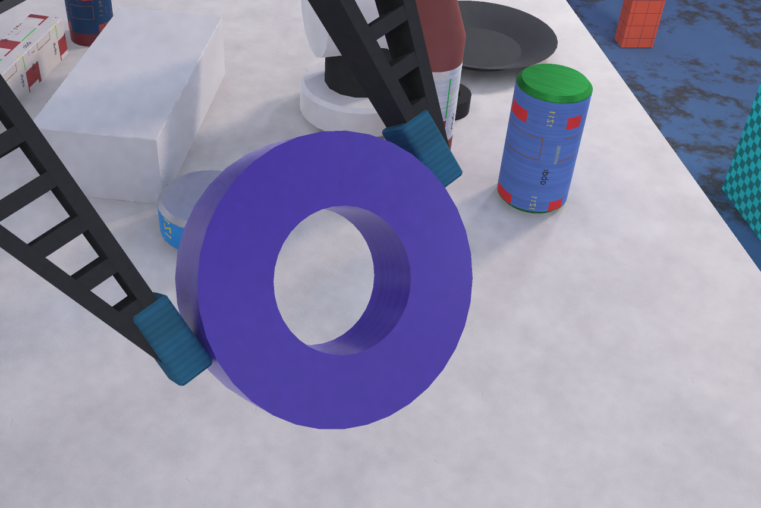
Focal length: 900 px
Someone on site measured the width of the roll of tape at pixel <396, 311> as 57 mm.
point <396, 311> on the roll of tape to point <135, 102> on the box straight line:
586 mm
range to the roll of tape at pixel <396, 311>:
179 mm
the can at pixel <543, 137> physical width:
56 mm
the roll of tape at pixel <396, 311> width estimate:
57 mm
